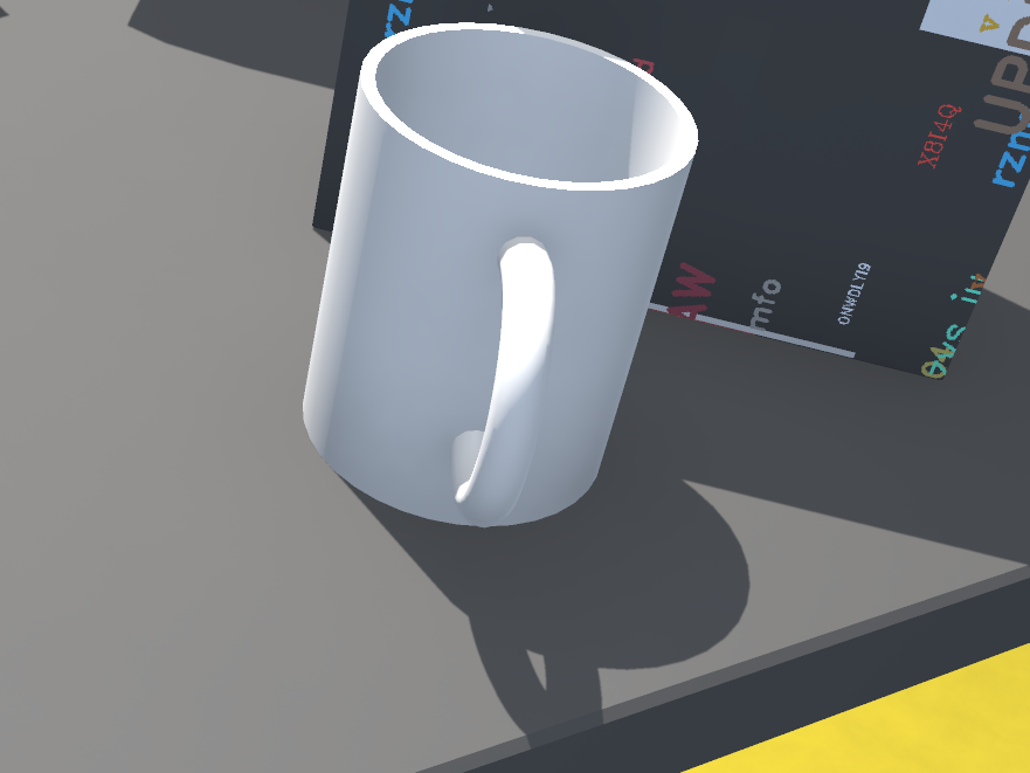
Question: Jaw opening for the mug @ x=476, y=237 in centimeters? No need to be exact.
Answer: 7 cm.

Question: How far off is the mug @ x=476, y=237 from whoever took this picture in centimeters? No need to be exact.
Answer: 34 cm.

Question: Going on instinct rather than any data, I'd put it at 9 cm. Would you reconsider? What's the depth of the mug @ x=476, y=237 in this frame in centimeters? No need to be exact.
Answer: 34 cm.

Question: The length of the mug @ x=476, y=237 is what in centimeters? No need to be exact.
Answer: 11 cm.

